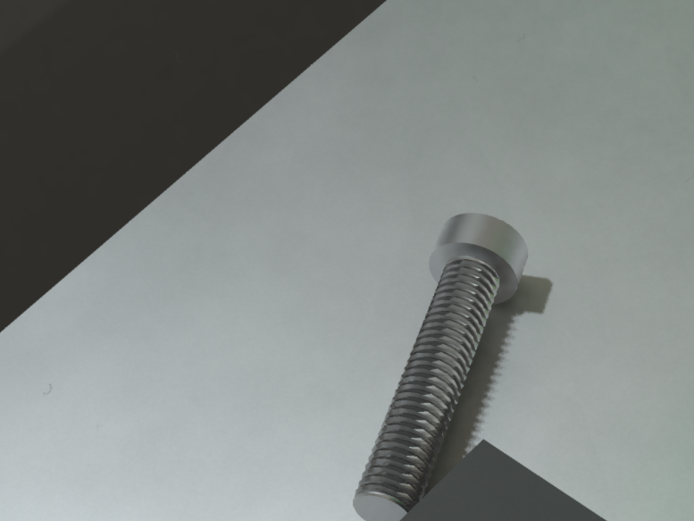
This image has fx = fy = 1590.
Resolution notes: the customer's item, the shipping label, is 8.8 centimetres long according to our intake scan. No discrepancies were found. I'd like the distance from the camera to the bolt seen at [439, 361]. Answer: About 40.2 centimetres.
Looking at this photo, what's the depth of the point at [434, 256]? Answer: About 42.9 centimetres.
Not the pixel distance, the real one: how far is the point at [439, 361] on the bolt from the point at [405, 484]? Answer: About 3.6 centimetres.
